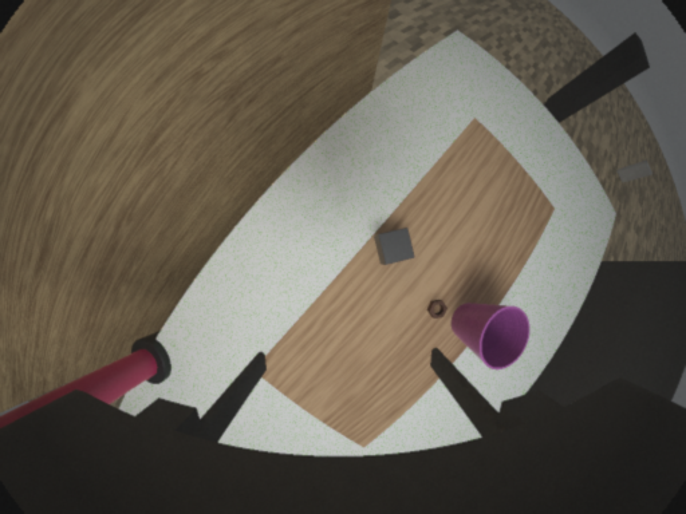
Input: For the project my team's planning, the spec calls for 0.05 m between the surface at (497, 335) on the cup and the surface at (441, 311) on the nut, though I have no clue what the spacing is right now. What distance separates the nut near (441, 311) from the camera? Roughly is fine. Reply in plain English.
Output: About 0.36 m.
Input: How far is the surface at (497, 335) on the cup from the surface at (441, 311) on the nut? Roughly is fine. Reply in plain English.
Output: 0.1 m
